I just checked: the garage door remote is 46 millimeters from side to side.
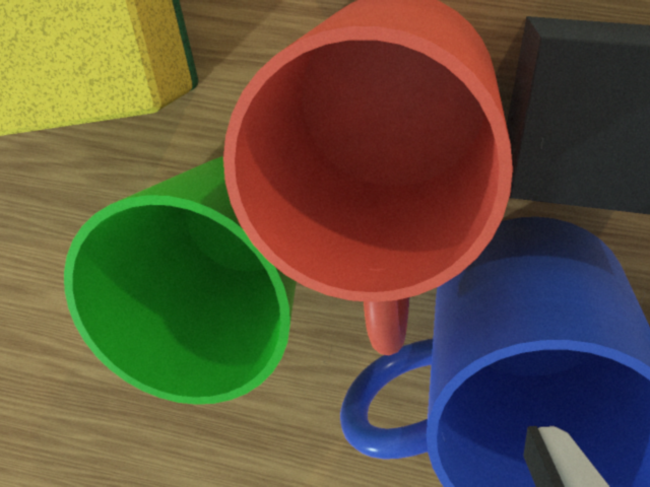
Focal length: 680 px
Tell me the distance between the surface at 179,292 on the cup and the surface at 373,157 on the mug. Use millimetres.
92 millimeters

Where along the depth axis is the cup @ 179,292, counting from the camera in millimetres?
267 millimeters

